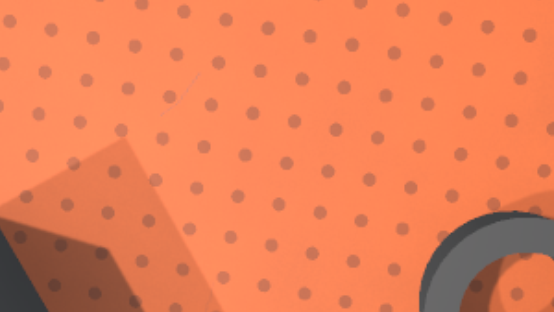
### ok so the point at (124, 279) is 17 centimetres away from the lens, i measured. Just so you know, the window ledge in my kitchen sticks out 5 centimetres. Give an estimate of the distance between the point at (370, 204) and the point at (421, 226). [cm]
1.5 cm.

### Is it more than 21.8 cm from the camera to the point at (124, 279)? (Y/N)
N.

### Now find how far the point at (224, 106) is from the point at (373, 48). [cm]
4.2 cm.

